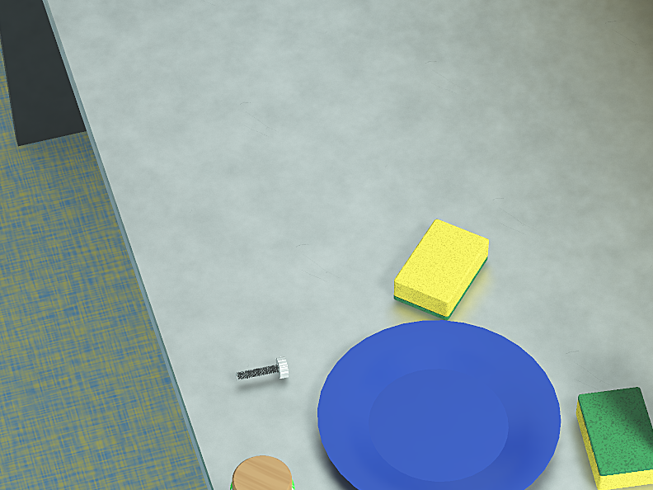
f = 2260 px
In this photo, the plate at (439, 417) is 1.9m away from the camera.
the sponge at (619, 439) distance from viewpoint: 1.86m.
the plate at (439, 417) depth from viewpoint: 1.9m.
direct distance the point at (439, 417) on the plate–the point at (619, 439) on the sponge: 0.15m.
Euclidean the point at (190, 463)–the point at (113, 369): 0.17m.
